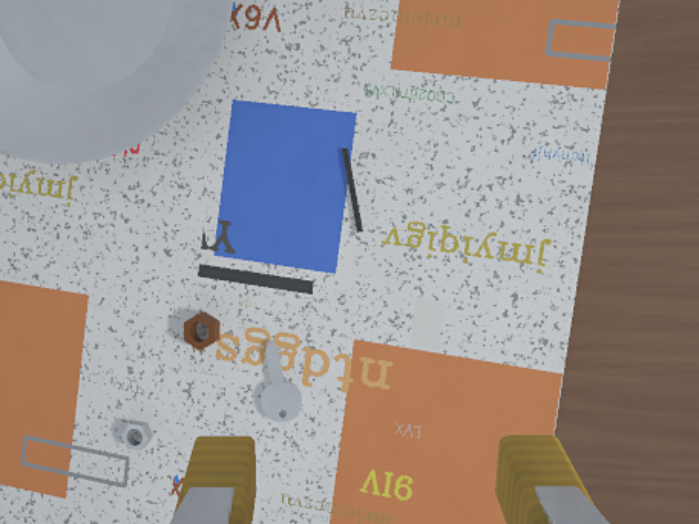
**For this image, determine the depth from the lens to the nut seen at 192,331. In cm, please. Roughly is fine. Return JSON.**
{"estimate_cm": 40}

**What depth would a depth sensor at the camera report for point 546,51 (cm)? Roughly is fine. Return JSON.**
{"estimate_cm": 36}

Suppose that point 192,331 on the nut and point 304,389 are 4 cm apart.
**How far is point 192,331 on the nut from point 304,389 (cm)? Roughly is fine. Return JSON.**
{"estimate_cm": 4}

